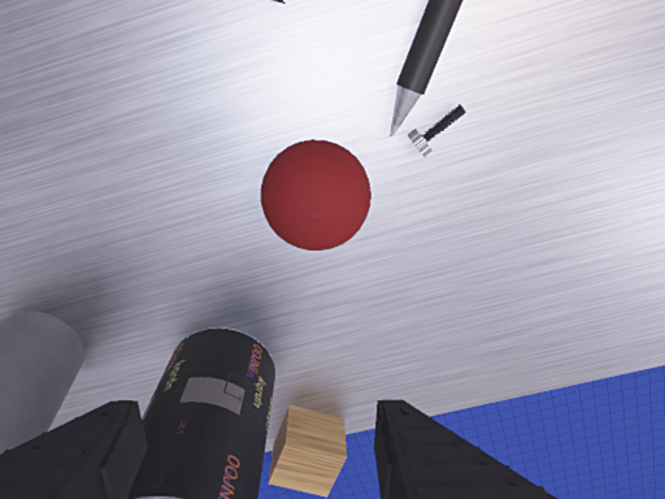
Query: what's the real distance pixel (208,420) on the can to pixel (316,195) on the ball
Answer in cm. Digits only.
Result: 11.5
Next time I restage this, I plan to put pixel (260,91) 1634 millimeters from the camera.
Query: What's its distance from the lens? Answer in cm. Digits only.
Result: 22.7
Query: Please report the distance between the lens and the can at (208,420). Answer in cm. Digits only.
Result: 21.3
